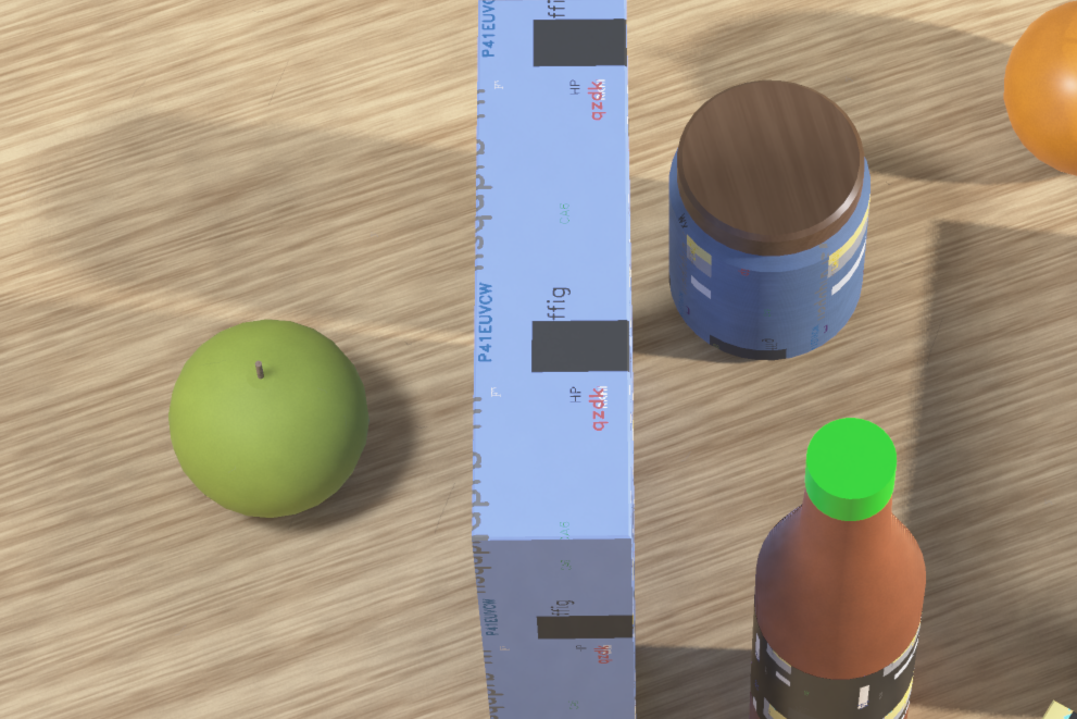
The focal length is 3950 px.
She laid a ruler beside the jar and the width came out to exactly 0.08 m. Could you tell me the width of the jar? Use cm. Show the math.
True size = 8.0 cm (given)
Answer: 8.0 cm
